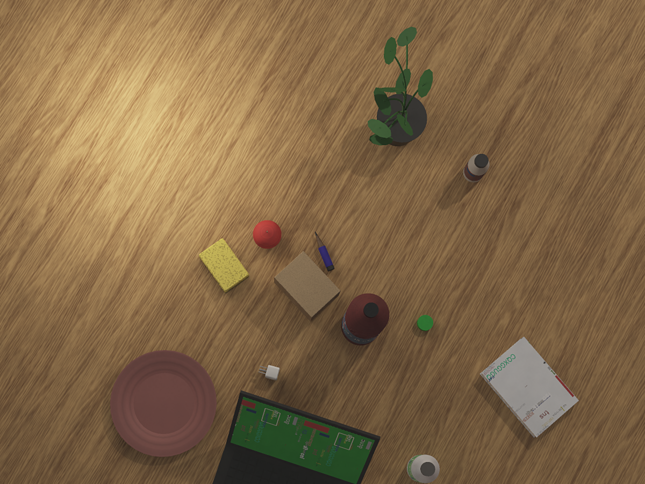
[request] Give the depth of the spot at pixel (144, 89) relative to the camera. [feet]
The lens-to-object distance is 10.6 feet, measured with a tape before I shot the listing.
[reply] 10.6 feet.
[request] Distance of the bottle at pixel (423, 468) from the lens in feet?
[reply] 9.6 feet.
